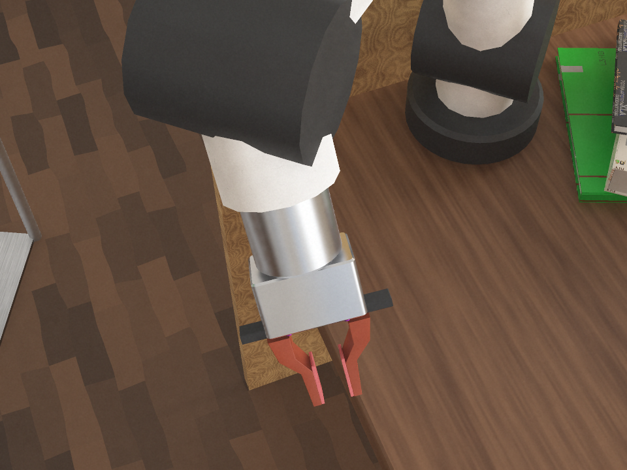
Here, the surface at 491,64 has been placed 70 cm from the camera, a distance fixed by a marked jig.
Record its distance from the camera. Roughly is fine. 70 cm.
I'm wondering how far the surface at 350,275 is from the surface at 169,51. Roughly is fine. Approx. 15 cm.
